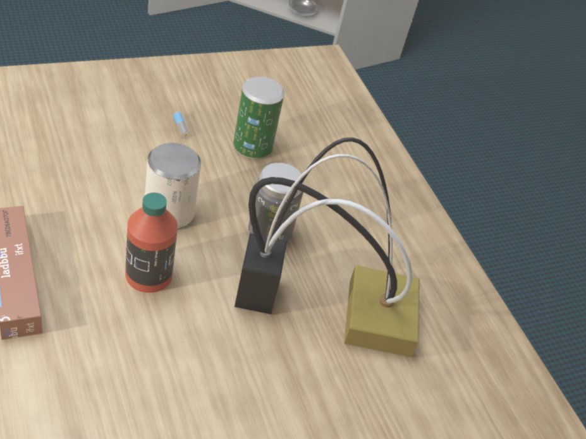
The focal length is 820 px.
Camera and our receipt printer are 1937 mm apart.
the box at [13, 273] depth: 1056 mm
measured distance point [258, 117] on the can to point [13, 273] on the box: 437 mm
